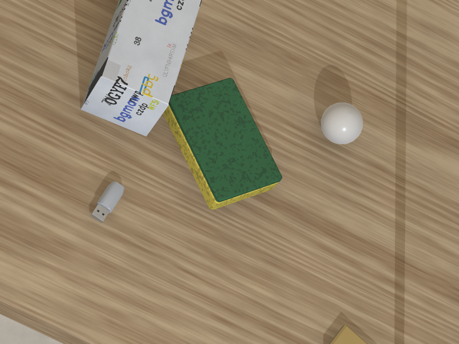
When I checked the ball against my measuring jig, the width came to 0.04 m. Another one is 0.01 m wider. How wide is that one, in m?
0.05 m.
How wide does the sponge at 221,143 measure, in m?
Approximately 0.08 m.
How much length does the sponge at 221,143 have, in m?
Approximately 0.11 m.
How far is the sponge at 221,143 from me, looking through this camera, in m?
Approximately 1.44 m.
